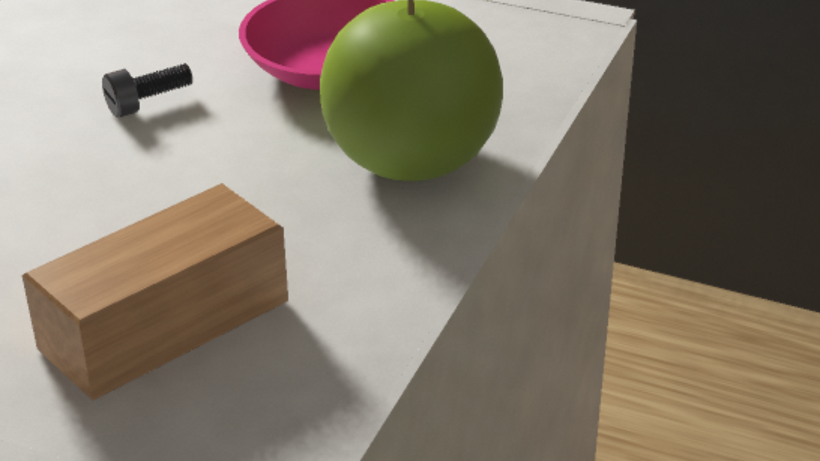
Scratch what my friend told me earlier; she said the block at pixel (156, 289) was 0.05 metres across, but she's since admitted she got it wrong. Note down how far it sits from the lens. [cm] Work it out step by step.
Actual span ≈ 4.9 cm
Edge pixels: (131, 224), (188, 350)
Apparent span = √((188 − 131)² + (350 − 224)²) = 138 px
Focal length ≈ 1650 px
Depth = focal length × actual span / apparent span = 1650 × 4.9 / 138 = 58.6 cm
